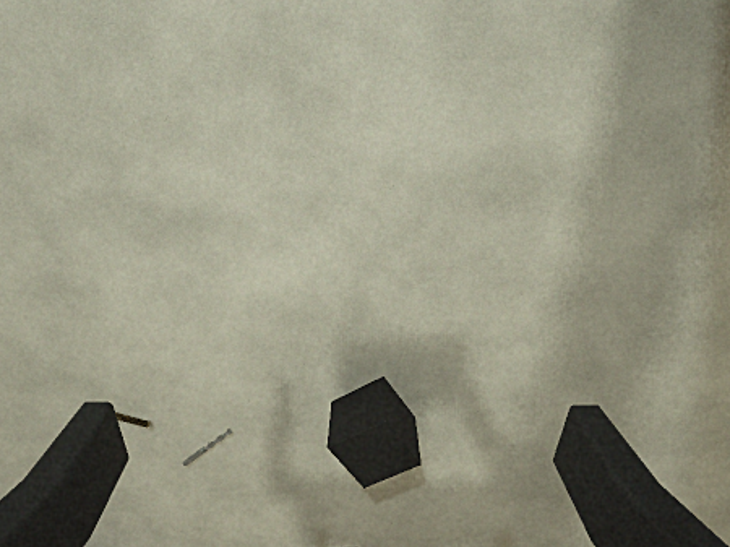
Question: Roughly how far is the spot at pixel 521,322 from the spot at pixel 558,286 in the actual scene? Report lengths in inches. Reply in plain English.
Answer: About 1.2 inches, straight-line.

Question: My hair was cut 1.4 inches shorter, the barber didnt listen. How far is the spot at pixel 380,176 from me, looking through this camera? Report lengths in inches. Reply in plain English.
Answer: Close to 9.9 inches.

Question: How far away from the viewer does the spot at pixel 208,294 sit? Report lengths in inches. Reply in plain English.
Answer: I'd estimate 11.1 inches.

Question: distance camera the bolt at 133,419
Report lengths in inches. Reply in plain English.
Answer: It's 12.6 inches away.

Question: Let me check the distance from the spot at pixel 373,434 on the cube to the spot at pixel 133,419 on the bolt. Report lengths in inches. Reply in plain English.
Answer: It comes to 6.8 inches.

